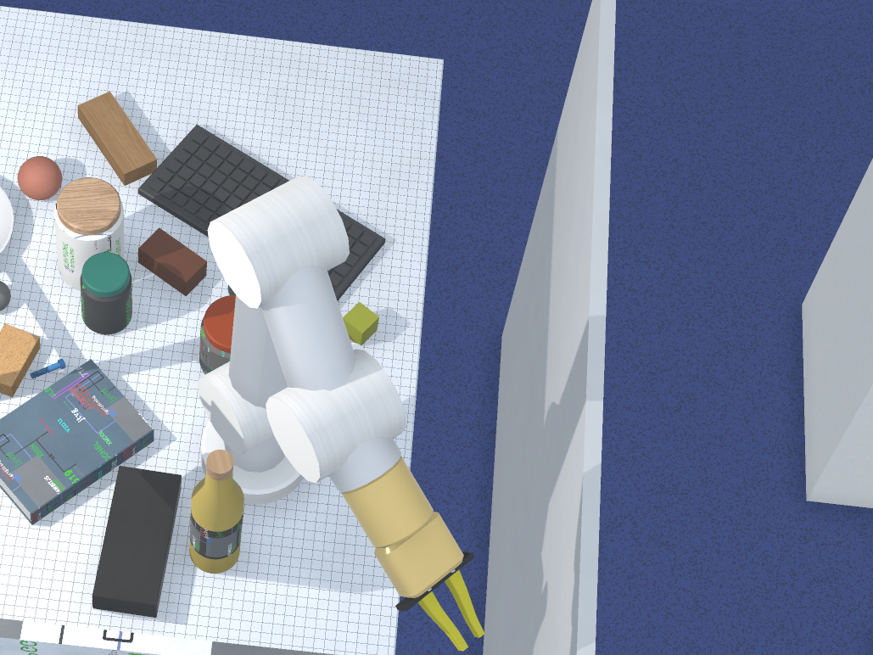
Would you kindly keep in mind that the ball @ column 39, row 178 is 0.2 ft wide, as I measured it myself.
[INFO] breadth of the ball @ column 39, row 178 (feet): 0.2
